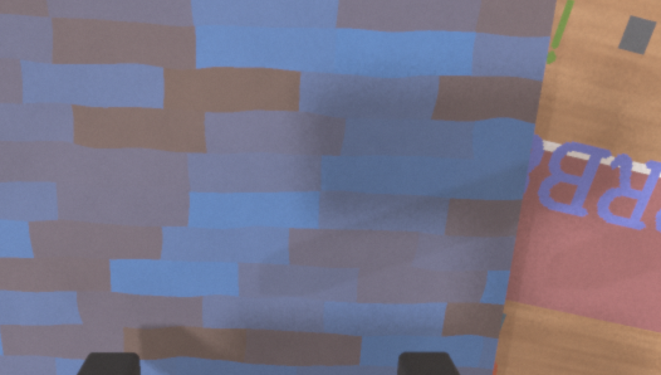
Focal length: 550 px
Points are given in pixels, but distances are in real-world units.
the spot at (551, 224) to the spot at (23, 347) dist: 13.4 centimeters
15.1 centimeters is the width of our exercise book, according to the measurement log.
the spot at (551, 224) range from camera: 13.8 centimeters
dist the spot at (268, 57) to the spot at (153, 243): 5.1 centimeters
